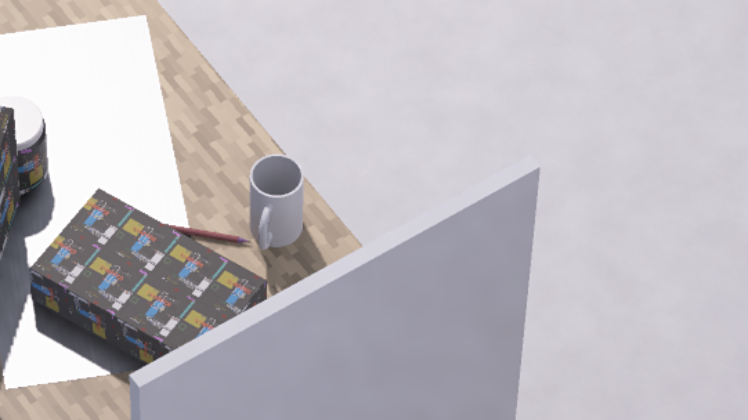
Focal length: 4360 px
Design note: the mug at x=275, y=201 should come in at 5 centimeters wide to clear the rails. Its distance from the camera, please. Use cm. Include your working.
Real size ~ 6.4 cm
Opposite edges: (250, 202), (302, 202)
Apparent size = 302 - 250 = 52 px
Depth = focal length * real size / apparent size = 4360 * 6.4 / 52 = 536.6 cm
